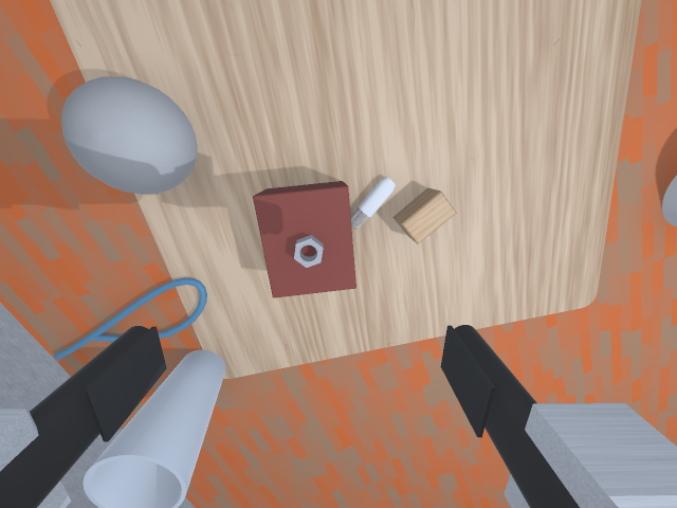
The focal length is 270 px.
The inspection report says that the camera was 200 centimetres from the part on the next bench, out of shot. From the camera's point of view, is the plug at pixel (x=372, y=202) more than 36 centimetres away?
Nope
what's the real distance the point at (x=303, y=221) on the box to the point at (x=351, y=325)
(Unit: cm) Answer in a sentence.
They're about 14 centimetres apart.
